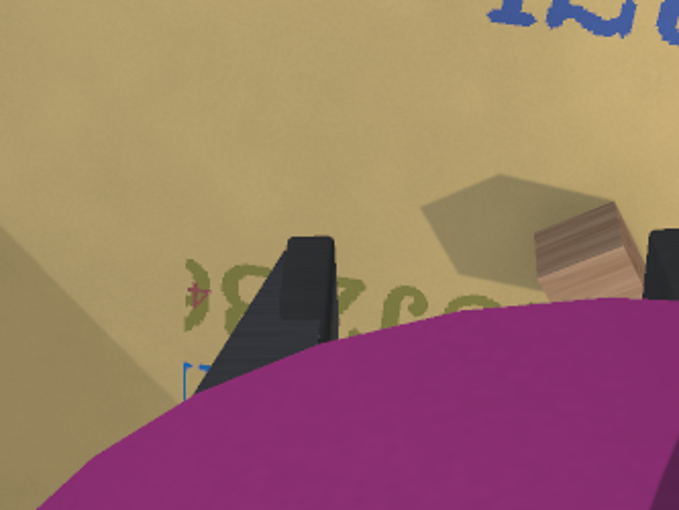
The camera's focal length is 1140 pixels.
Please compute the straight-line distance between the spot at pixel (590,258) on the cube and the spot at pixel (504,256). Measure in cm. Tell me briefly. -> I'd say 2.9 centimeters.
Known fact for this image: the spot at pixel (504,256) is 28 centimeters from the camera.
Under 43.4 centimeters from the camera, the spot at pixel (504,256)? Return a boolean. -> true
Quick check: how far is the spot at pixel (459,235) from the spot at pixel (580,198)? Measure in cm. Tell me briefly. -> 3 centimeters
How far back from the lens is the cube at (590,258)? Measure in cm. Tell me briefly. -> The camera is 25.4 centimeters from the cube at (590,258).
